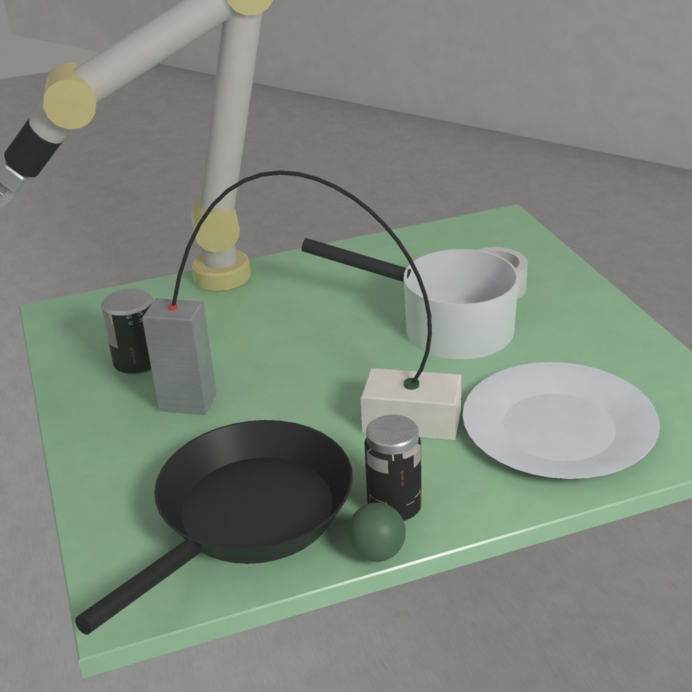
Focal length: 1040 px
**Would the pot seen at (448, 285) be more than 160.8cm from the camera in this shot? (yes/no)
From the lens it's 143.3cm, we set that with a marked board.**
no

